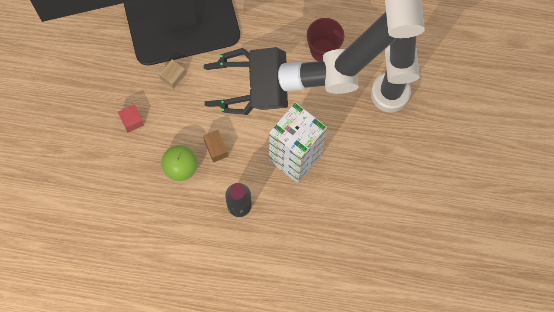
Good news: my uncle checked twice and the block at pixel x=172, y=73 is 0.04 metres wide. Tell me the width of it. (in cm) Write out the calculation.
True size = 4.0 cm (as stated)
There's nothing to calculate: the width is 4.0 cm.
